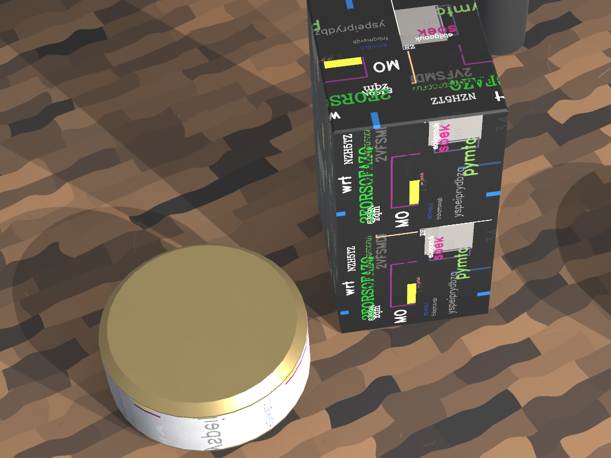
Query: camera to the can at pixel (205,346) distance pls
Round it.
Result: around 22 inches
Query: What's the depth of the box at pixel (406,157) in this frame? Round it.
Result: around 21 inches
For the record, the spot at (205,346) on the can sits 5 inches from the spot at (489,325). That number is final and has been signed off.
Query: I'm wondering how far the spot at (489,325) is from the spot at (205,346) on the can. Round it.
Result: 5 inches
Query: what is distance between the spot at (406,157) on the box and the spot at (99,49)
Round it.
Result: around 10 inches
